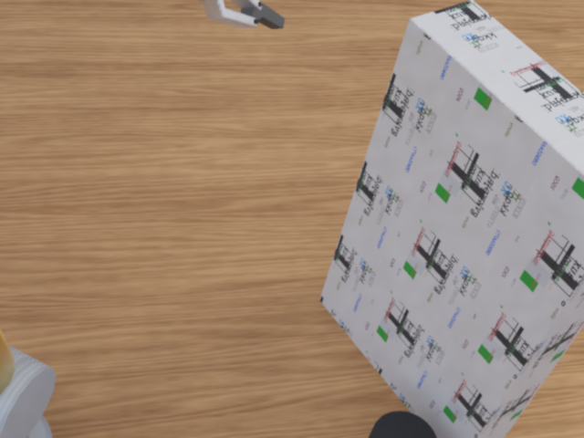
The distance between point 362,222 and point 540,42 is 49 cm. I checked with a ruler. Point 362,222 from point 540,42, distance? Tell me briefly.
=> The answer is 49 cm.
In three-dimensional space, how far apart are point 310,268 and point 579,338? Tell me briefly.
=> It comes to 22.7 cm.
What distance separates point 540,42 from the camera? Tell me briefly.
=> 101 cm.
